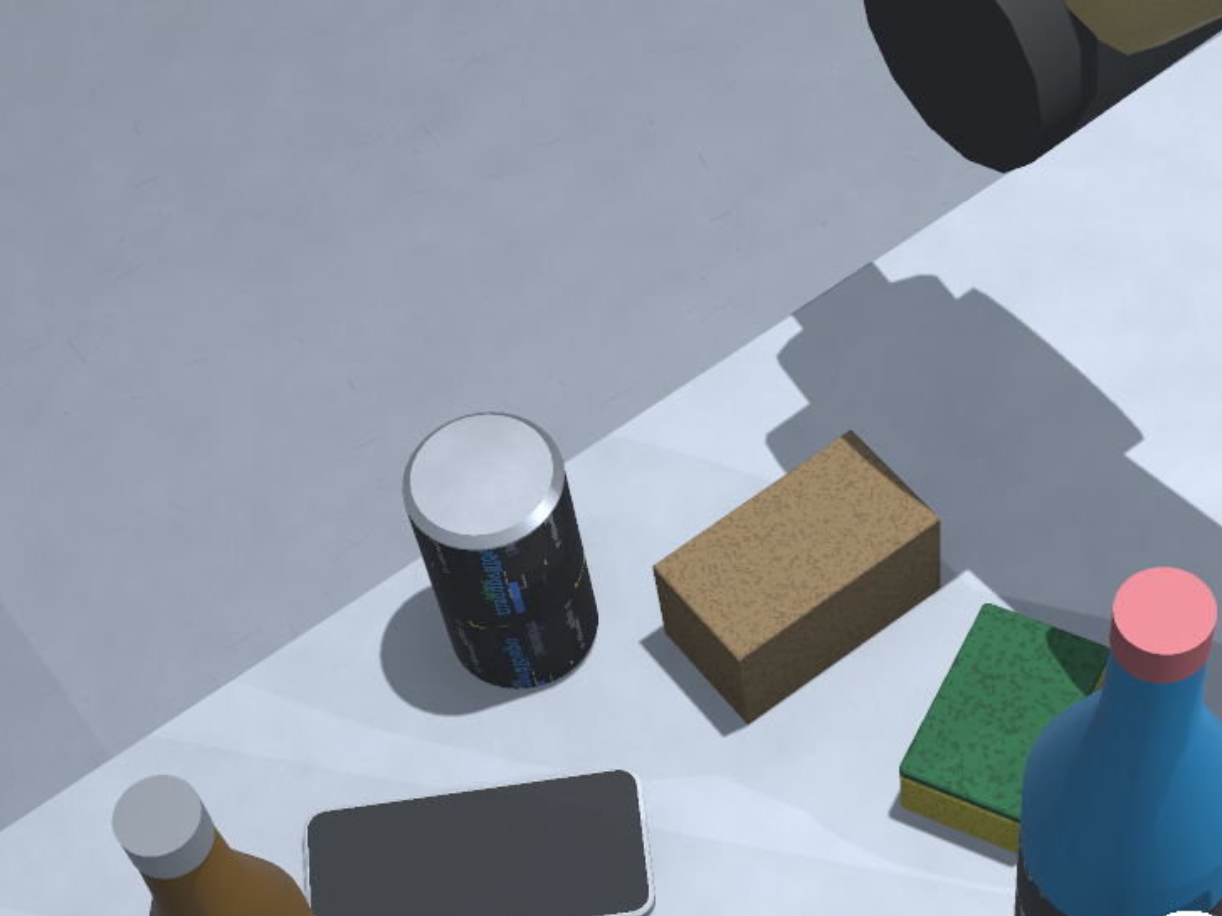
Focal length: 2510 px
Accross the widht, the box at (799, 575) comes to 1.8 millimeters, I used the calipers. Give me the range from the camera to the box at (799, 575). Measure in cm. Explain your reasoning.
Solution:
1.8 millimeters can't be right, so I'll go by the picture.
True size ≈ 7.8 cm
Edges: (748, 500), (853, 648)
Apparent size = sqrt((853 - 748)^2 + (648 - 500)^2) = 181 px
Distance = focal length * true size / apparent size = 2510 * 7.8 / 181 = 108.2 cm
